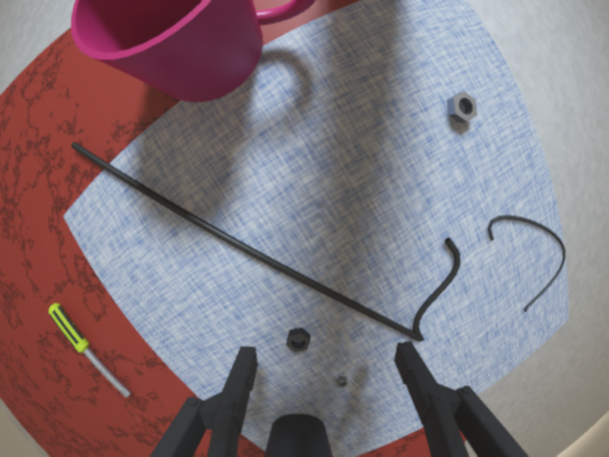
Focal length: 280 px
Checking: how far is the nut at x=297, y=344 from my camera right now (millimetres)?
196
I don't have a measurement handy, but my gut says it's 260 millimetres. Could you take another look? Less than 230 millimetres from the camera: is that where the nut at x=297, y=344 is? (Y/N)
Y.
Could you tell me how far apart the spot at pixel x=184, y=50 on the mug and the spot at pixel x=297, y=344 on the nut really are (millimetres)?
196
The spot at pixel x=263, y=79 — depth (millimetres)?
158
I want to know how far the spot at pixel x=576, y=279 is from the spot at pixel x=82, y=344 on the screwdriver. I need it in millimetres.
2032
